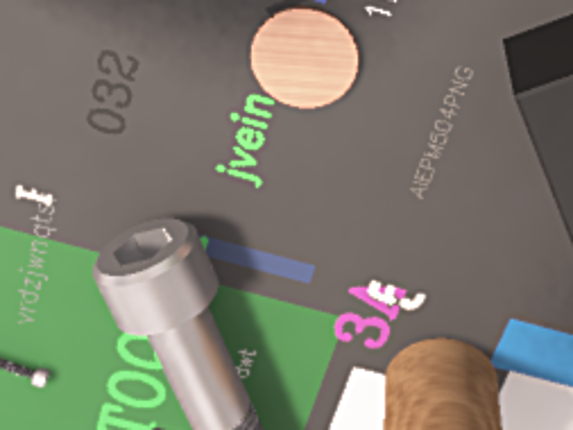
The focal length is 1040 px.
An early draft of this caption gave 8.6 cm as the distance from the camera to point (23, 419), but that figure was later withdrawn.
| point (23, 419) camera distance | 28.7 cm |
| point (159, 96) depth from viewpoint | 23 cm |
